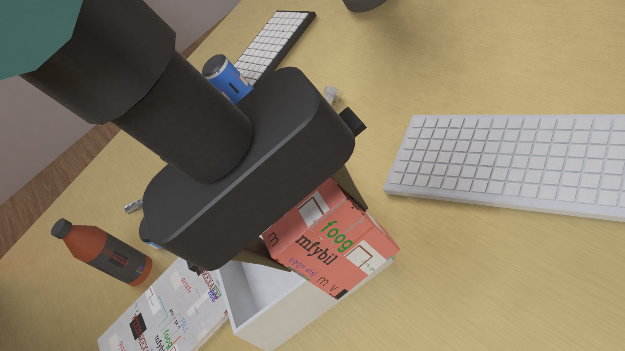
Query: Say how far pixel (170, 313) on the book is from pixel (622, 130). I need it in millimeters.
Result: Close to 653 mm.
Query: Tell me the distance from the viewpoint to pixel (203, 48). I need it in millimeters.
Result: I'd estimate 1234 mm.
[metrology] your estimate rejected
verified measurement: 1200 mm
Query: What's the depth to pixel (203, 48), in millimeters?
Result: That's 1200 mm.
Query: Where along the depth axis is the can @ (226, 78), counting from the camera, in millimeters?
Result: It's 833 mm away.
